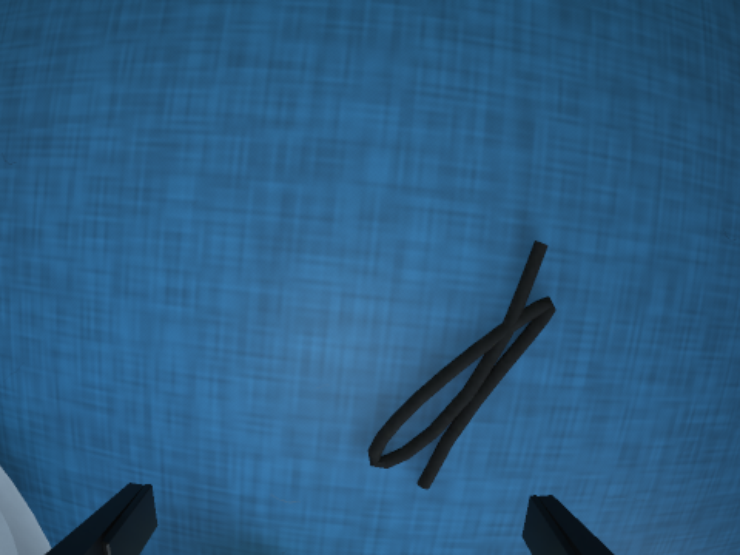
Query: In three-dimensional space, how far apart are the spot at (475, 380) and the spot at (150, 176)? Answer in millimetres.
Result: 140
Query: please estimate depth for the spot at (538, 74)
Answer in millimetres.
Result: 168
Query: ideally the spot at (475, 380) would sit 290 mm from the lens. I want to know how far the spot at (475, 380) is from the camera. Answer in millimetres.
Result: 176
